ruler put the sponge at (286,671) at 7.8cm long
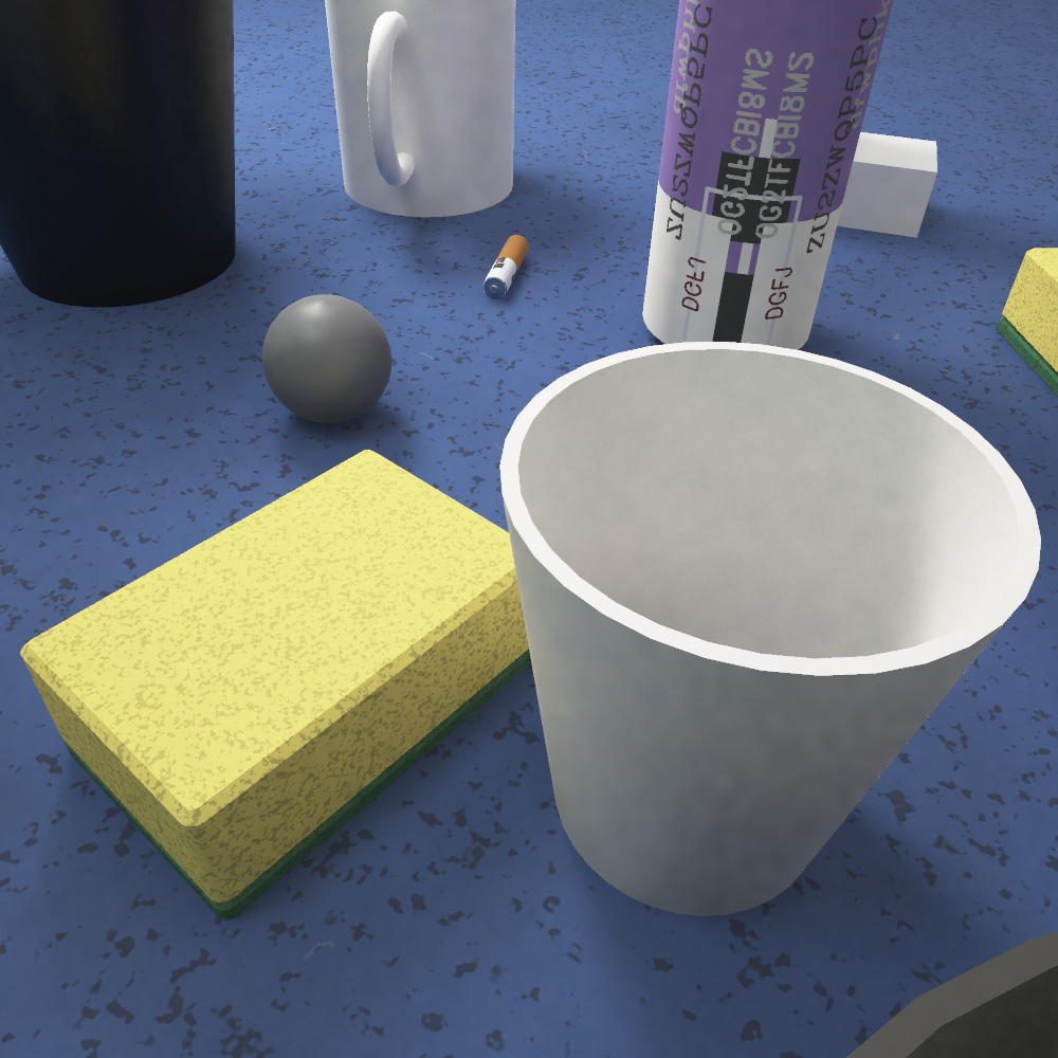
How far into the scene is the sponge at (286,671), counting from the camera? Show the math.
Actual size ≈ 7.8 cm (from the question)
Edges: (110, 798), (455, 501)
Size in pixels = sqrt((455 - 110)^2 + (798 - 501)^2) = 455 px
Focal length ≈ 930 px
Distance = focal length * actual size / size in pixels = 930 * 7.8 / 455 = 15.9 cm
